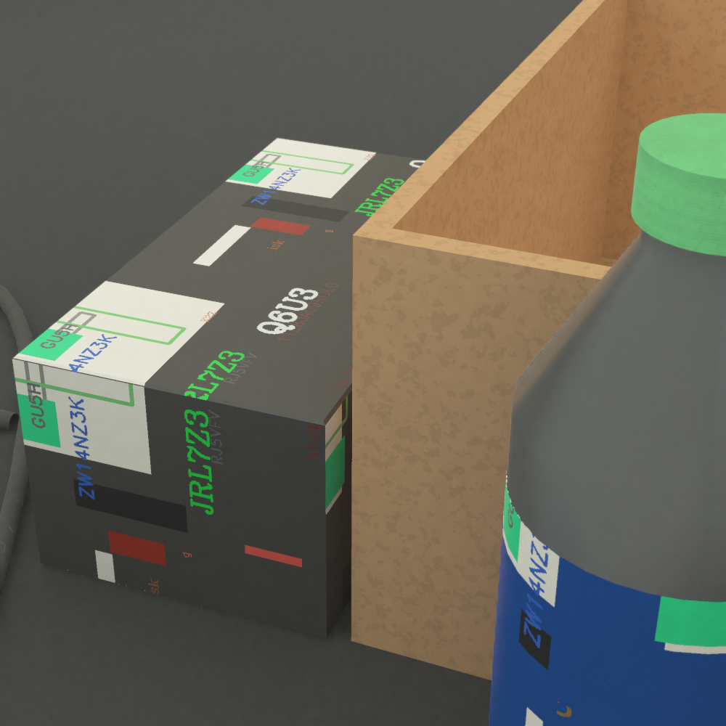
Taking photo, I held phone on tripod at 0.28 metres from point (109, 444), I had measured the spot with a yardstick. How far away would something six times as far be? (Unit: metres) 1.68 metres.
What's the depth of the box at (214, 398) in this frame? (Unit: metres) 0.265 metres.
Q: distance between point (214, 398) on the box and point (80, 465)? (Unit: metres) 0.039 metres.
